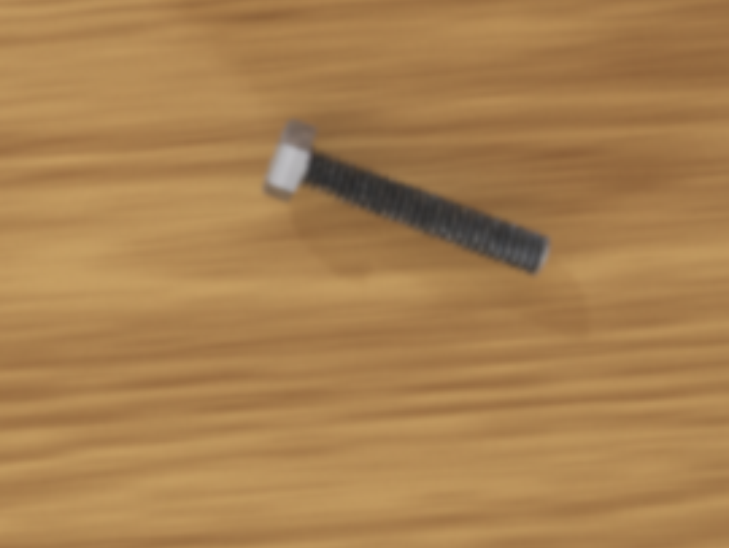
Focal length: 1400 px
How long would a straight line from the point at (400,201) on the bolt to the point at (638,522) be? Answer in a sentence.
In the real scene, the point at (400,201) on the bolt and the point at (638,522) are separated by 4.9 cm, point to point.
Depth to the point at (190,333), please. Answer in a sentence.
Relative to the camera, the point at (190,333) sits at a depth of 16.1 cm.
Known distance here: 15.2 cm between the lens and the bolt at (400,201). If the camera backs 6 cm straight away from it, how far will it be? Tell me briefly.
That would be 21.2 cm.
